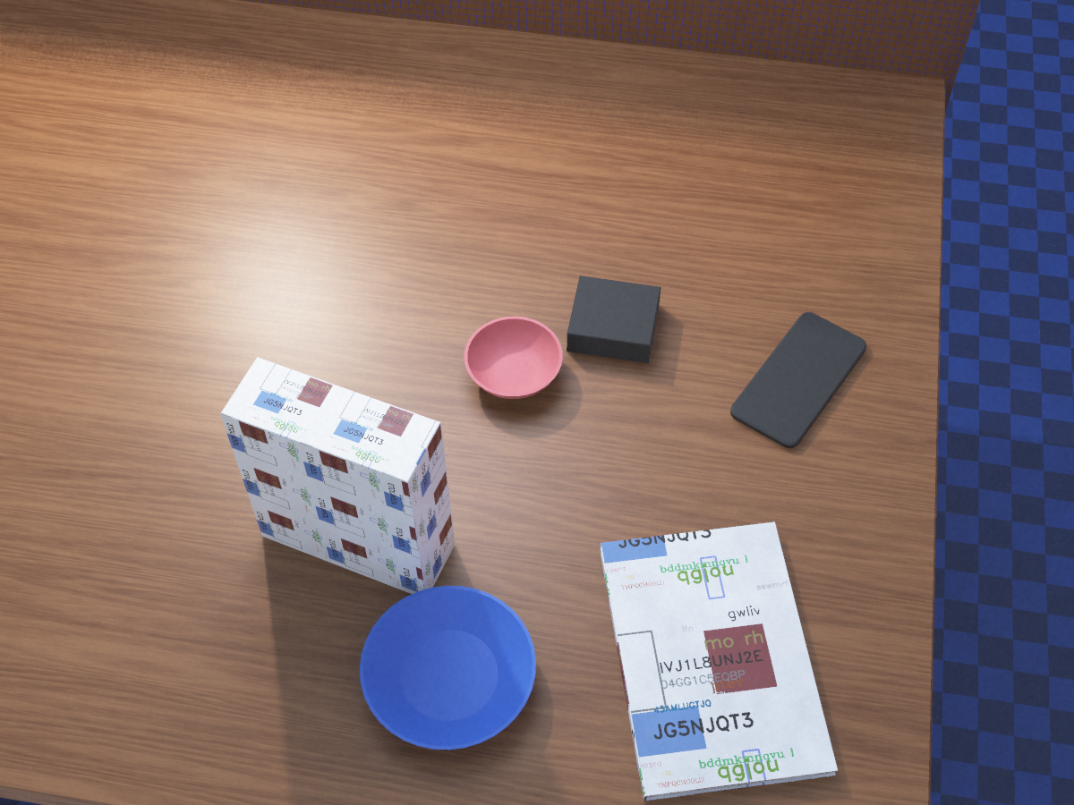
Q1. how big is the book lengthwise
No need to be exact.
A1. 23cm

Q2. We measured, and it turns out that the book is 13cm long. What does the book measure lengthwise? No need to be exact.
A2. 13cm

